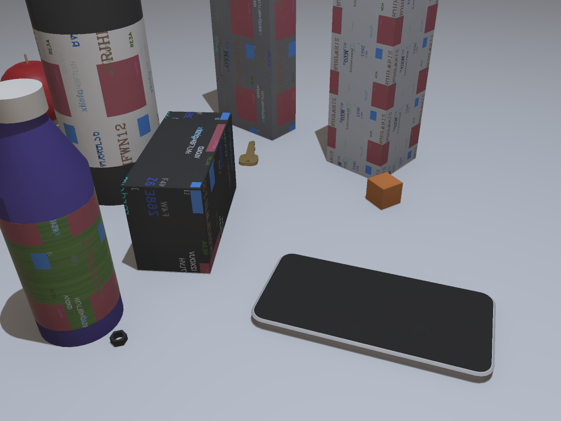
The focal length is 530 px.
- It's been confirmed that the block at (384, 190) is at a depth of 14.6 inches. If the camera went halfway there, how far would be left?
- 7.3 inches.
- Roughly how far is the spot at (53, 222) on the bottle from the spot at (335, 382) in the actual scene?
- Roughly 5.9 inches.
